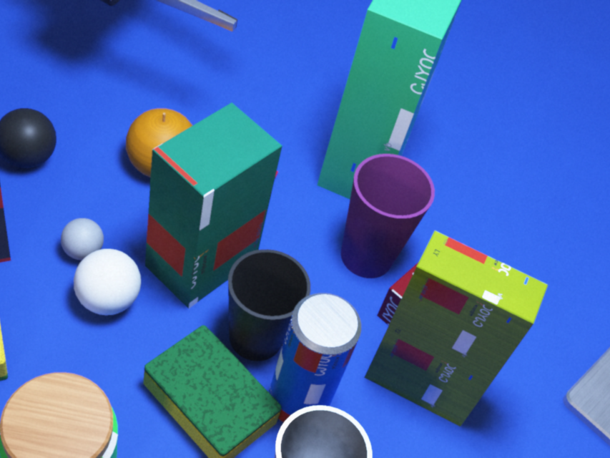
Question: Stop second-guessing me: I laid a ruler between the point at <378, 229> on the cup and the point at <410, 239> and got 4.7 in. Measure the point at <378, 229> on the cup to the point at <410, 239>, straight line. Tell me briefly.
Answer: 4.7 in

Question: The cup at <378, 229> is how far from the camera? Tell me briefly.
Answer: It's 31.9 in away.

